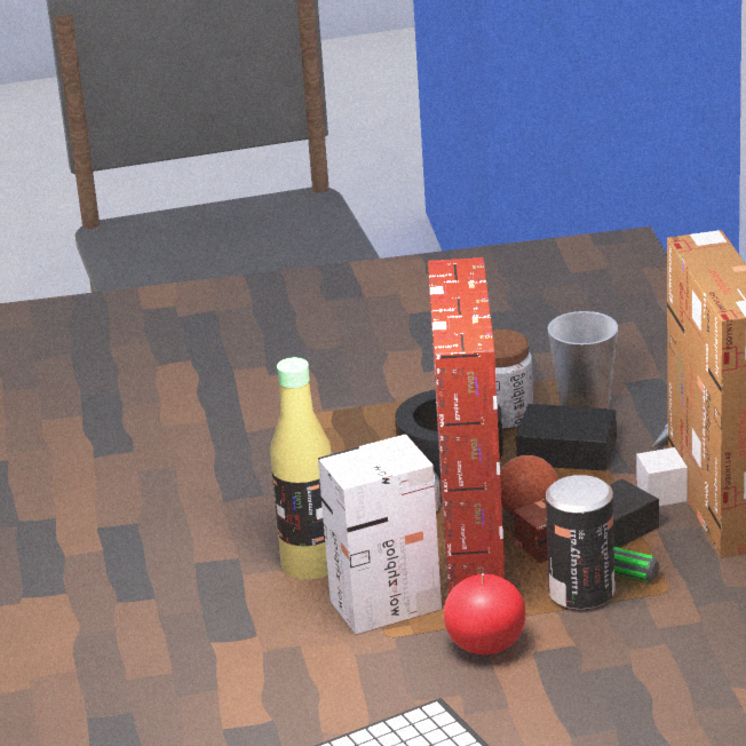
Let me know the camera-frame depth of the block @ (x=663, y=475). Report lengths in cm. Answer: 281
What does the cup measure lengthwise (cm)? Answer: 11
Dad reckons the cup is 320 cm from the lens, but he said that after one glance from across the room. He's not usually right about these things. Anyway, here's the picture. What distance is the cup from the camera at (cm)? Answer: 292
